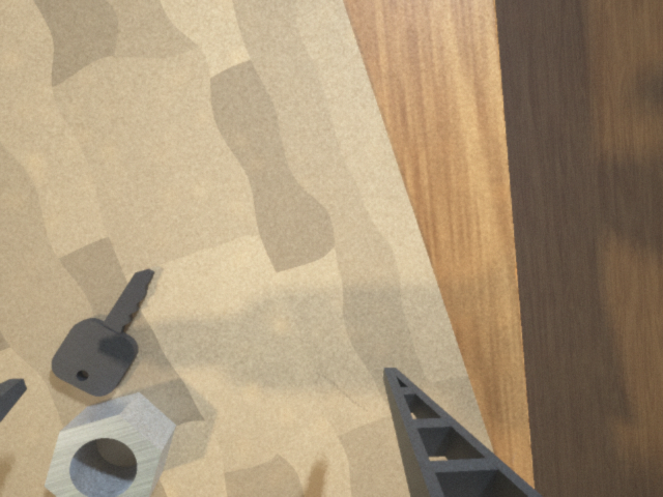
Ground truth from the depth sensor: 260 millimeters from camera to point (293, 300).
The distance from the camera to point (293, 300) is 260 millimeters.
